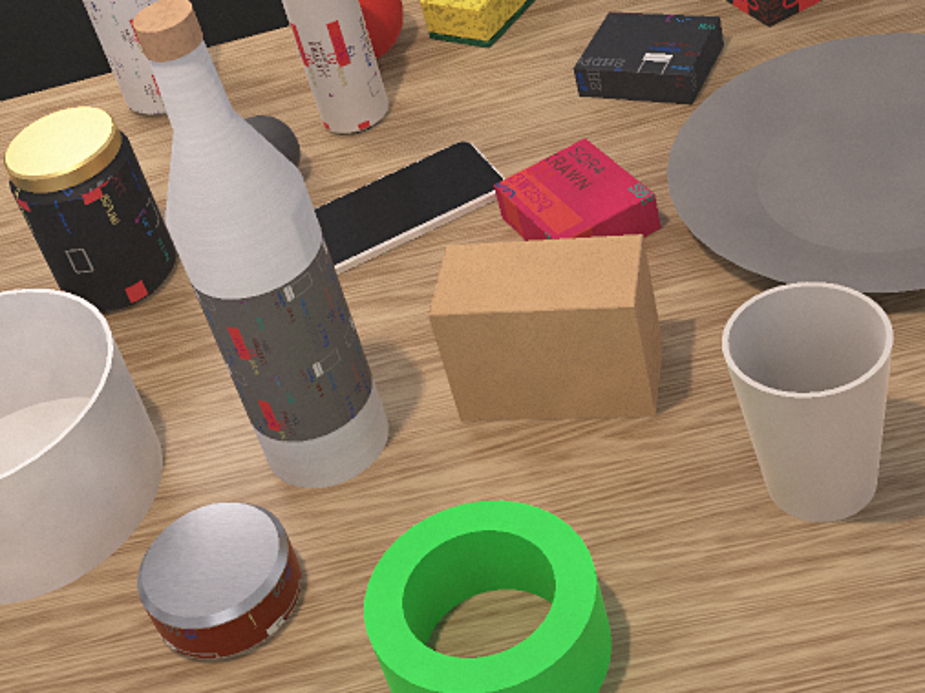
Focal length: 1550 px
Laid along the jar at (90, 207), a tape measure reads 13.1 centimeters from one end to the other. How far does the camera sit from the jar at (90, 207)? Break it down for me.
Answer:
Real span = 13.1 cm (from the question)
Edges: (45, 118), (137, 301)
Apparent span = √((137 - 45)² + (301 - 118)²) = 205 px
Depth = focal length · real span / apparent span = 1550 · 13.1 / 205 = 99.0 cm
